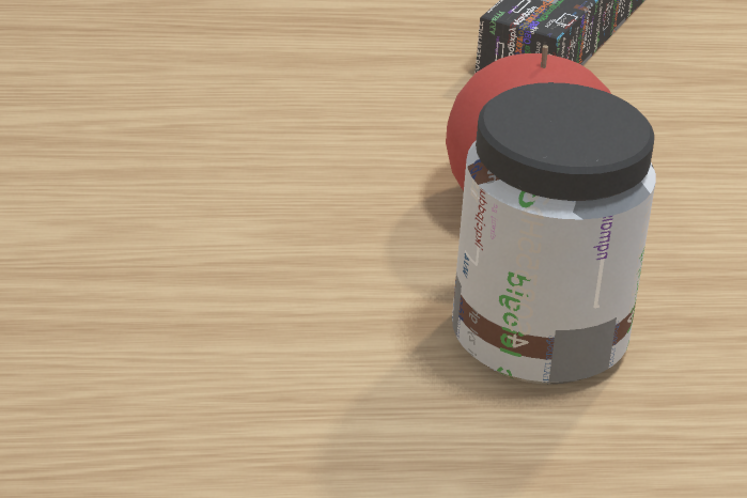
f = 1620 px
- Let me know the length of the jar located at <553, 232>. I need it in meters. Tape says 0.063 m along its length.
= 0.063
